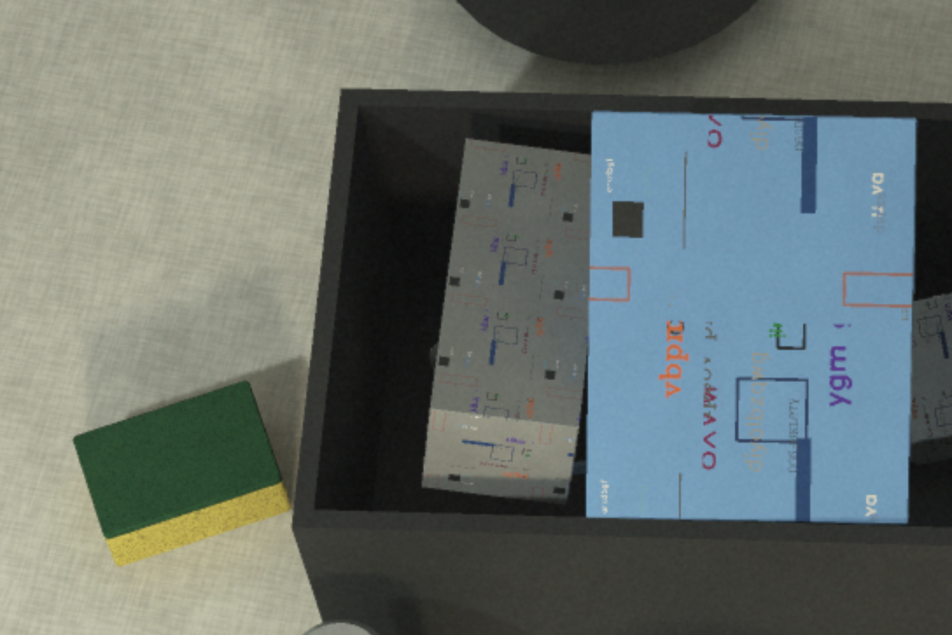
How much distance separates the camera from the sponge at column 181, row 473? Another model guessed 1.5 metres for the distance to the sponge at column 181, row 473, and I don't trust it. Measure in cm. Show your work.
Actual span: about 9.9 cm
Edge pixels: (94, 502), (270, 444)
Apparent span = sqrt((270 - 94)^2 + (502 - 444)^2) = 185 px
Focal length: about 4840 px
Depth = focal length * actual span / apparent span = 4840 * 9.9 / 185 = 259.0 cm
